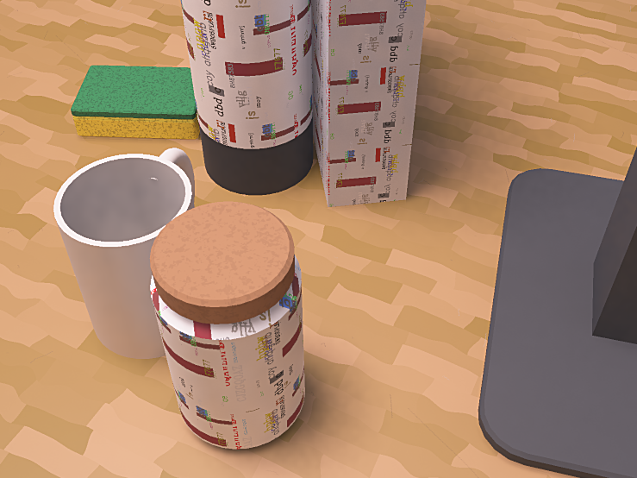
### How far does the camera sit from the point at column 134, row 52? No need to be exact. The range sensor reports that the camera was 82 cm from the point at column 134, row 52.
82 cm

